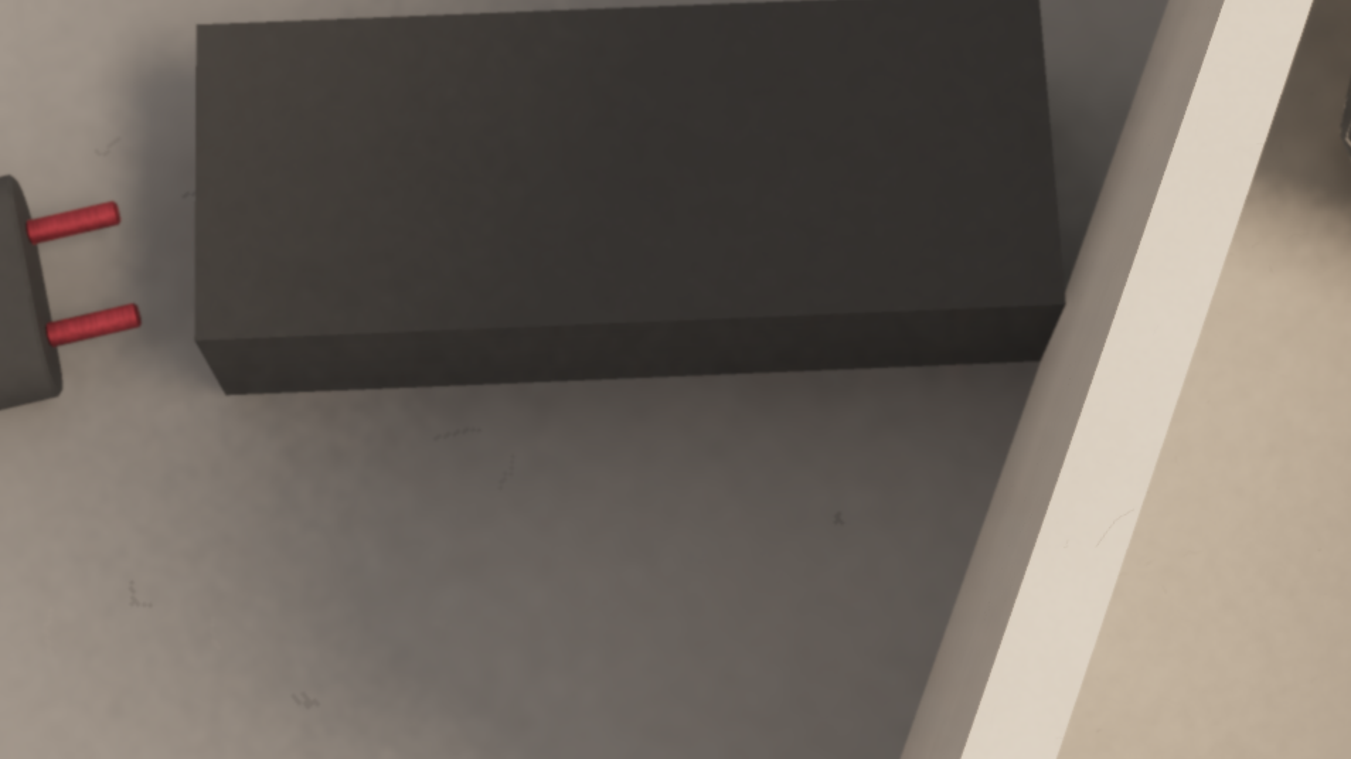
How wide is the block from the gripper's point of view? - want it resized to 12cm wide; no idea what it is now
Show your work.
Depth ~ 48.1 cm
Opposite edges: (617, 7), (632, 376)
Span in pixels = sqrt((632 - 617)**2 + (376 - 7)**2) = 369 px
Focal length ~ 2850 px
Physical span = depth * span in pixels / focal length = 48.1 * 369 / 2850 = 6.2 cm
